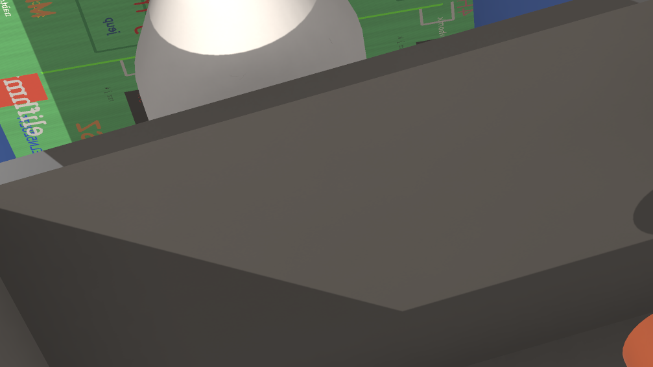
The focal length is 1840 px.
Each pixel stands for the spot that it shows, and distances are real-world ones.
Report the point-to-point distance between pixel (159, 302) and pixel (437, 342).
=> approx. 10 cm
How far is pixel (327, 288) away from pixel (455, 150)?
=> approx. 7 cm
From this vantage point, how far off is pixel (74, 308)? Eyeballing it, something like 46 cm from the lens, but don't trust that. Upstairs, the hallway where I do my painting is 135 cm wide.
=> approx. 48 cm
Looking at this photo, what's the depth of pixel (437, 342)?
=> approx. 55 cm
